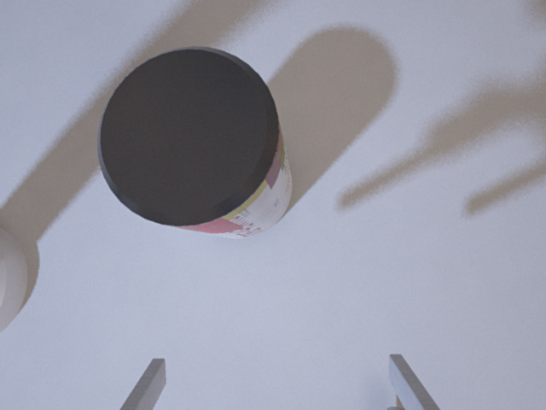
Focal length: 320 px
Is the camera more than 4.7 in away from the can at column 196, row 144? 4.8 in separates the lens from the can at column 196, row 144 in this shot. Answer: yes
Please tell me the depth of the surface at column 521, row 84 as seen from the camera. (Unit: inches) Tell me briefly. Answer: The camera sees the surface at column 521, row 84 at a depth of 8.8 in.
